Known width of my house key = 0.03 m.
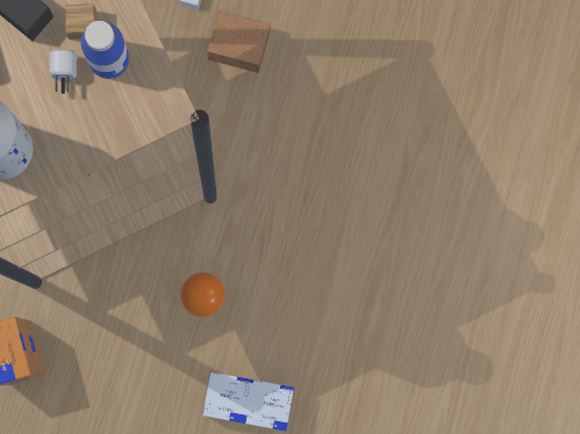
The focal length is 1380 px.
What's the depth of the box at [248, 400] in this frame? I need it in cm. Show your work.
Actual size ≈ 6.8 cm
Edges: (244, 423), (252, 380)
Size in the image = √((252 - 244)² + (423 - 380)²) = 44 px
Depth = focal length × actual size / size in the image = 1380 × 6.8 / 44 = 213.3 cm
